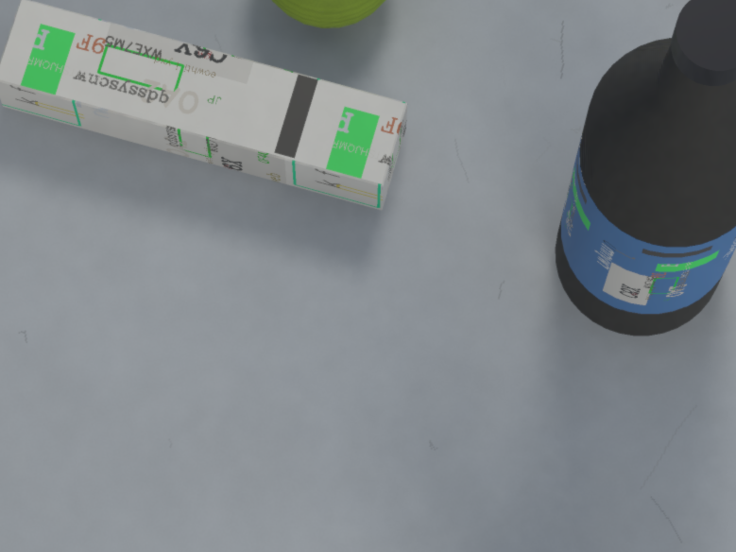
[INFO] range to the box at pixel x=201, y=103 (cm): 132.8
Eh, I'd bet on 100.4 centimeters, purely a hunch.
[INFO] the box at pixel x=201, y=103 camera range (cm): 132.8
